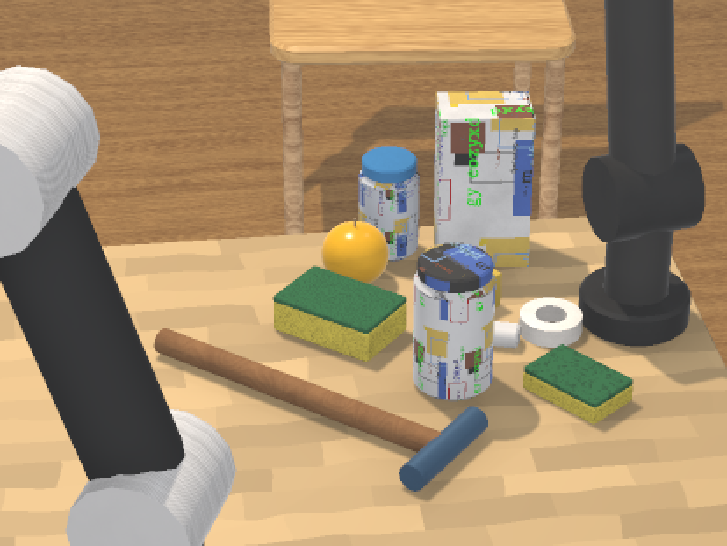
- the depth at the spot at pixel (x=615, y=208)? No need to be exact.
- 207 cm
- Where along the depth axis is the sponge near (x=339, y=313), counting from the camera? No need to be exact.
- 213 cm
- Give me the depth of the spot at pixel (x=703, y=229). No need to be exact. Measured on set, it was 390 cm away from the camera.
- 390 cm
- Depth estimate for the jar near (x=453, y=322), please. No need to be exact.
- 219 cm
